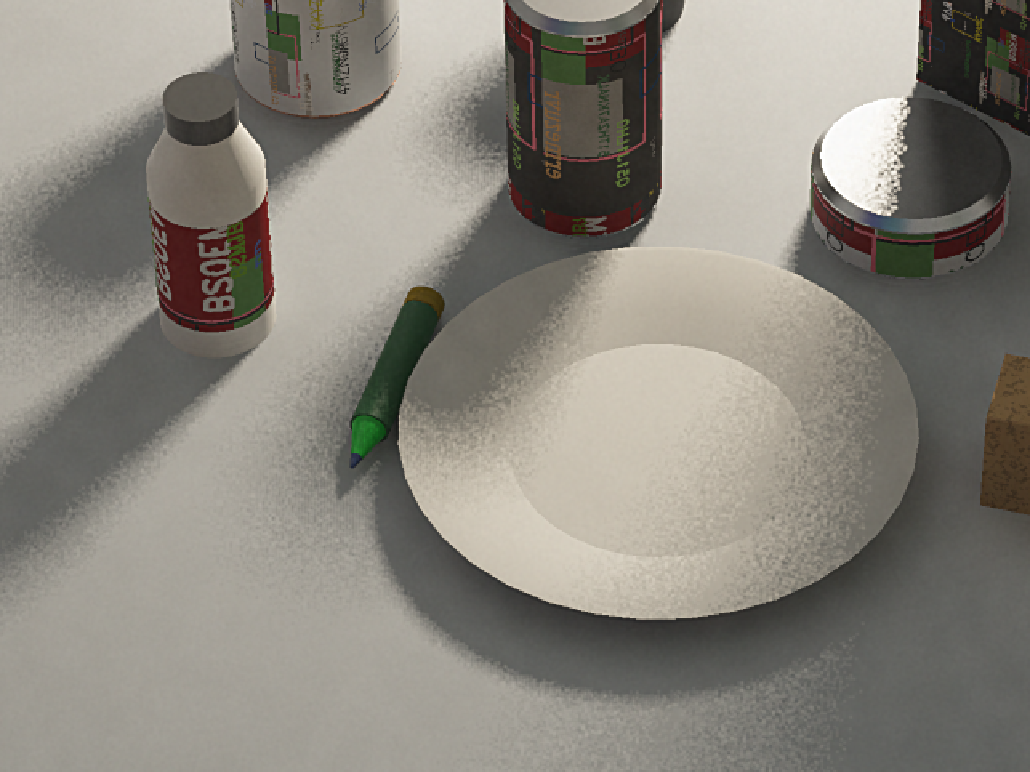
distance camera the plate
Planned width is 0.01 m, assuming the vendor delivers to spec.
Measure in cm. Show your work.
Physical size: about 21.0 cm
Edges: (399, 433), (918, 433)
Size in the image = 918 - 399 = 519 px
Focal length: about 4800 px
Distance from the camera = focal length * physical size / size in the image = 4800 * 21.0 / 519 = 194.2 cm
